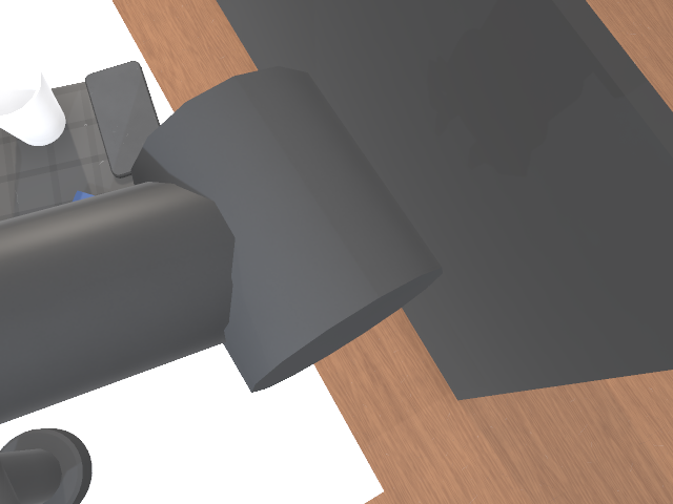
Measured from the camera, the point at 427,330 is 127.6 cm away.
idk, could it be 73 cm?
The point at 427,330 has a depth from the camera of 127.6 cm.
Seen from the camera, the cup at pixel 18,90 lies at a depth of 75.6 cm.
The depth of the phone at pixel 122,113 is 77.7 cm.
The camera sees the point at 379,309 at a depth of 19.4 cm.
